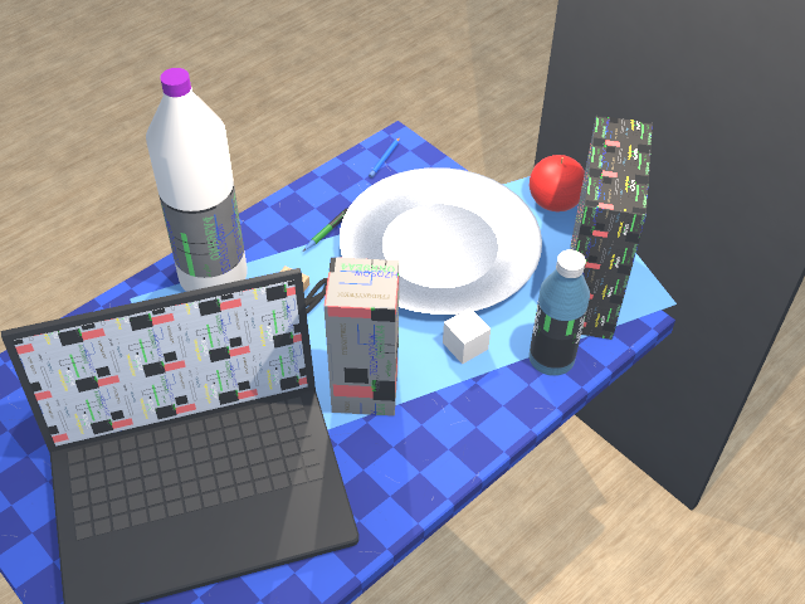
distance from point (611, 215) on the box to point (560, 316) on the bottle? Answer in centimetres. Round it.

Approx. 12 cm.

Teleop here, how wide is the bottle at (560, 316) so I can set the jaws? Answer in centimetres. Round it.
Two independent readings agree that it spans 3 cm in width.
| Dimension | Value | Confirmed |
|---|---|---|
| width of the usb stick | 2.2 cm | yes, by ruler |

3 cm.

